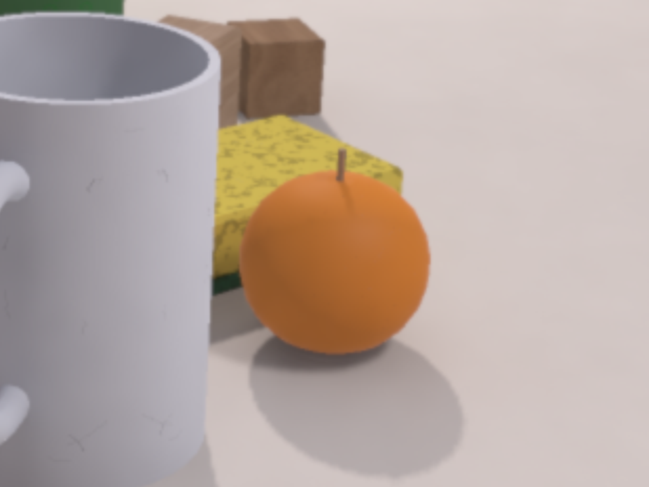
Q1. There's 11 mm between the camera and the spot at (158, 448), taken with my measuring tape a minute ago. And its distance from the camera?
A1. I think there's been a mix-up: it looks like 511 mm, not 11 mm.

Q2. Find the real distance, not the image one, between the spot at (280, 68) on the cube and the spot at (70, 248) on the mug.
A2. I'd say 323 mm.

